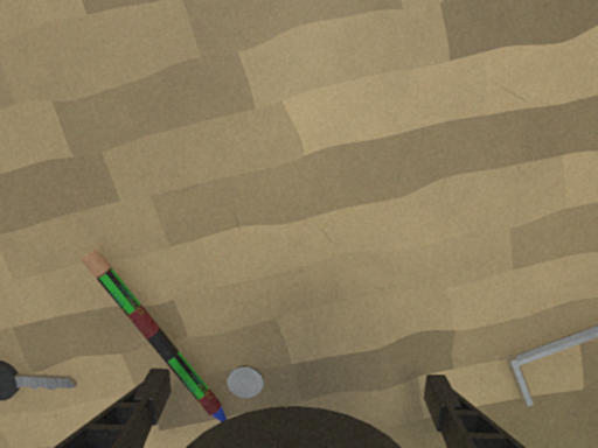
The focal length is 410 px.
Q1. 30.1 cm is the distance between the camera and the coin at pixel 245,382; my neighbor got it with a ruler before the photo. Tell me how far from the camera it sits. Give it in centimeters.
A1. 30.1 cm

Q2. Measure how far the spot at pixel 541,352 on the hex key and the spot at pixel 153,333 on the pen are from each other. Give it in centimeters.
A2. 26.7 cm

